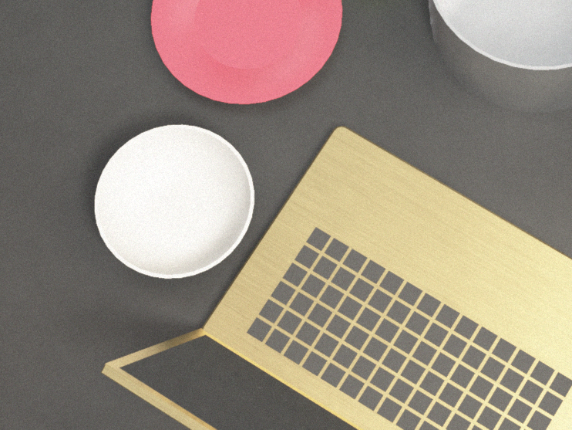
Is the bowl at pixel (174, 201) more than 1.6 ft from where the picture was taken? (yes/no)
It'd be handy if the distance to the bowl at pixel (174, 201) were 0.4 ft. Yes
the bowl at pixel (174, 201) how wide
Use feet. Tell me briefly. About 0.5 ft across.
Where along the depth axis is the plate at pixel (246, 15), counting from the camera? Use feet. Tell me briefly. It's roughly 5.1 ft from the lens.
